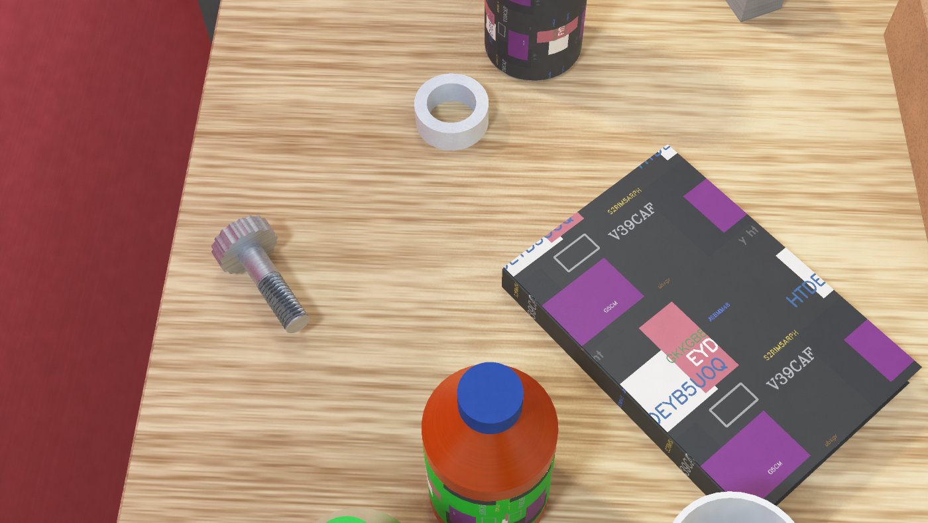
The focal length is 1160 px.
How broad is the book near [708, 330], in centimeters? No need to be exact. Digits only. 14
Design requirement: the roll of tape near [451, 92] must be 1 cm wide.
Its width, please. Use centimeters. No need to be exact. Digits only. 5
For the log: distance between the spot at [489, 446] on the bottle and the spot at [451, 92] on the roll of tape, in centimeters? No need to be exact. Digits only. 30
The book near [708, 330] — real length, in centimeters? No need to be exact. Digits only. 20
